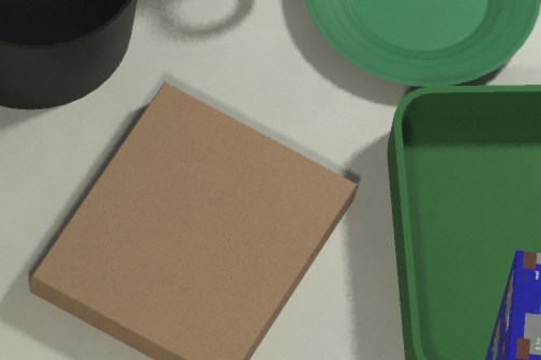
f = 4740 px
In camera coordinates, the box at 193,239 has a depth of 359 centimeters.
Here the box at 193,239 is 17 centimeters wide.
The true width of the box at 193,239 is 17 centimeters.
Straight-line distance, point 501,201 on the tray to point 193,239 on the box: 24 centimeters.
